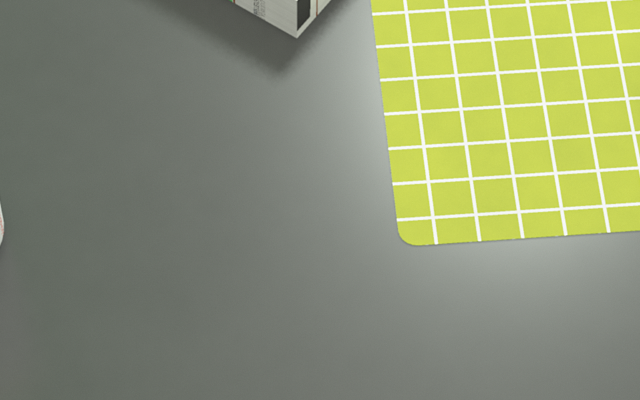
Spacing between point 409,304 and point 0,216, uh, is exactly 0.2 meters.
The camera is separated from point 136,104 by 1.2 meters.
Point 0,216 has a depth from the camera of 1.14 meters.
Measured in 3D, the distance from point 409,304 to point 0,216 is 0.2 meters.
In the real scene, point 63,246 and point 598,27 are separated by 0.3 meters, point to point.
